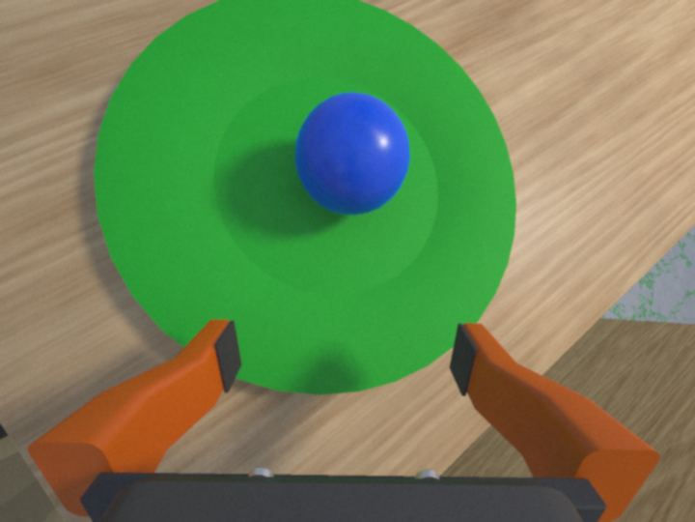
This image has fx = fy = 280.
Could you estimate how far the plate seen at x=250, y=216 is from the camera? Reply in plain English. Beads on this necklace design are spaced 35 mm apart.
The camera is separated from the plate seen at x=250, y=216 by 153 mm.
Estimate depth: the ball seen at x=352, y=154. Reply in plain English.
The distance from the camera to the ball seen at x=352, y=154 is 112 mm.
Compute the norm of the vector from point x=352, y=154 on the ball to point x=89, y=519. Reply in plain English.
The 3D distance between point x=352, y=154 on the ball and point x=89, y=519 comes to 200 mm.
